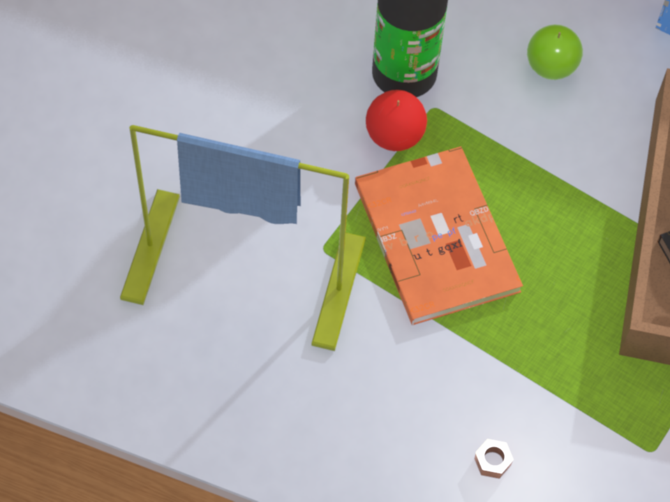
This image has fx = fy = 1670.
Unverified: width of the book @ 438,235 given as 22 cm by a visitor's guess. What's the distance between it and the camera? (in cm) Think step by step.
Actual span ≈ 14.8 cm
Edges: (384, 256), (490, 213)
Span in the image = √((490 − 384)² + (256 − 213)²) = 114 px
Distance from the camera = focal length × actual span / span in the image = 1670 × 14.8 / 114 = 216.8 cm
